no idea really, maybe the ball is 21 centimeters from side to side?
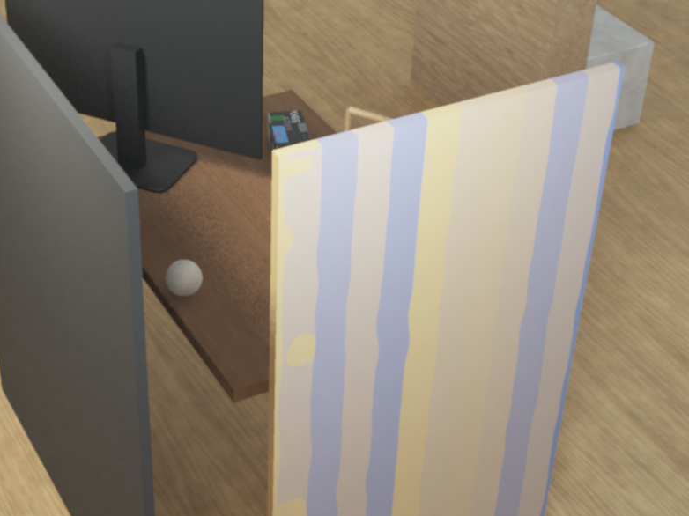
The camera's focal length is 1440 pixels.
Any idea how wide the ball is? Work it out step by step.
Depth: about 261.1 cm
Endpoints: (166, 277), (201, 277)
Apparent size = 201 - 166 = 35 px
Actual size = depth * apparent size / focal length = 261.1 * 35 / 1440 = 6.3 cm
